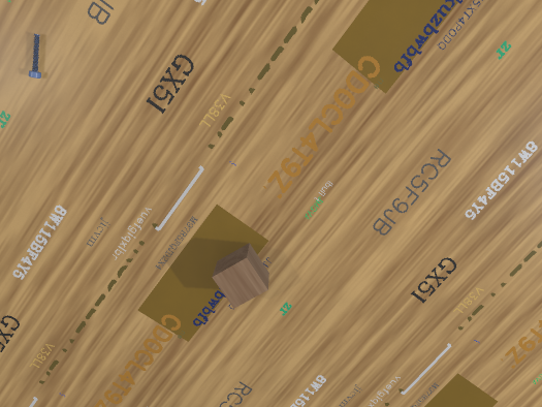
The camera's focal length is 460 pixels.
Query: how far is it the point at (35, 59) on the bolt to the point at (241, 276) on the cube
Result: 20.7 cm.
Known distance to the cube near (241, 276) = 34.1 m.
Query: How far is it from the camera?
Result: I think there's been a mix-up: it looks like 34.1 cm, not 34.1 m.
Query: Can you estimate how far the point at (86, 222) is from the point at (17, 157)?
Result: 6.7 cm.
